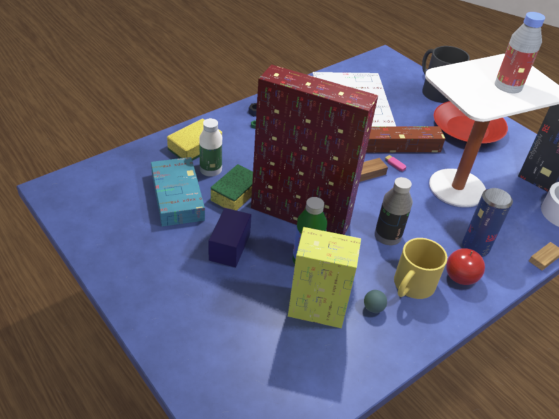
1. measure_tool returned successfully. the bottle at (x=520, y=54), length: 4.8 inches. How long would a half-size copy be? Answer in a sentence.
That would be 2.4 inches.
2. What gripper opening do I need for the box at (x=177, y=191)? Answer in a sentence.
In reality, the box at (x=177, y=191) is 2.9 inches wide.
